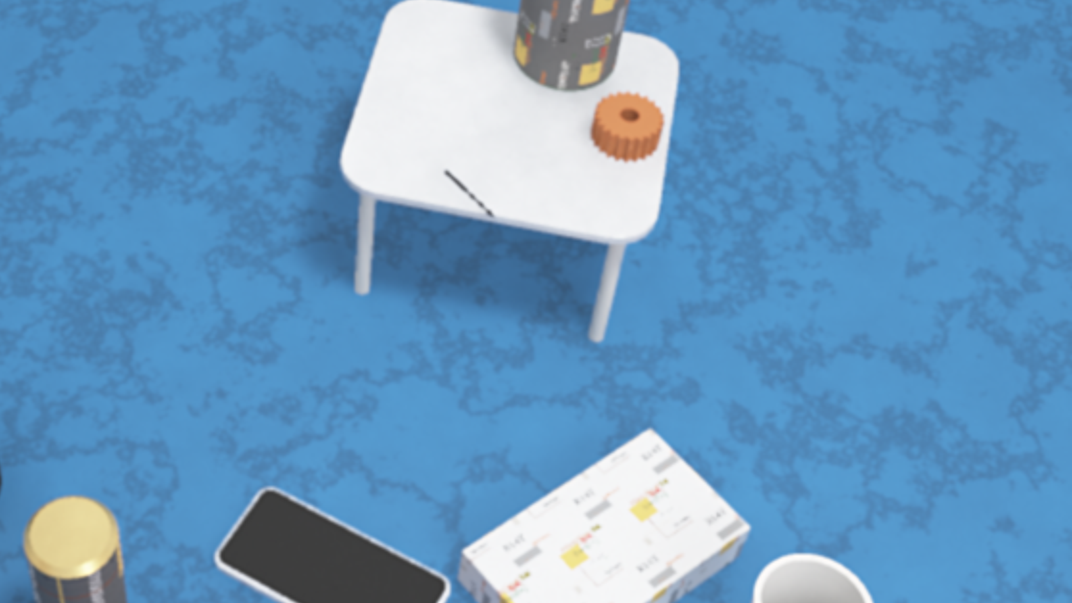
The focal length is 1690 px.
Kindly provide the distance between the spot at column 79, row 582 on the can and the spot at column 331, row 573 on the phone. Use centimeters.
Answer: 19.8 cm
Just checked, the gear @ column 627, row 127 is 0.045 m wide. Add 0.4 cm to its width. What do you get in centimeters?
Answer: 4.9 cm
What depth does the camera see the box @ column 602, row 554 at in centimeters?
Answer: 106.3 cm
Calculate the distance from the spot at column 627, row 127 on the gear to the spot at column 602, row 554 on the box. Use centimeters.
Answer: 28.7 cm
